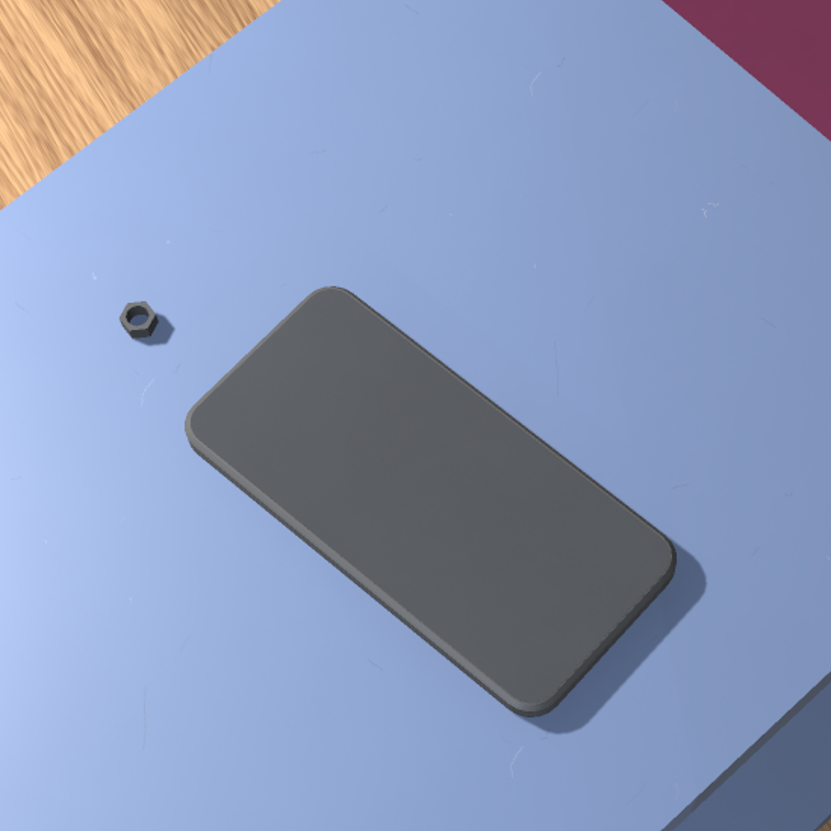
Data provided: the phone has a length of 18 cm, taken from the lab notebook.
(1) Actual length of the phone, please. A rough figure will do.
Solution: 18 cm.
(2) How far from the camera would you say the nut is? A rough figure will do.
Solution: Approx. 75 cm.
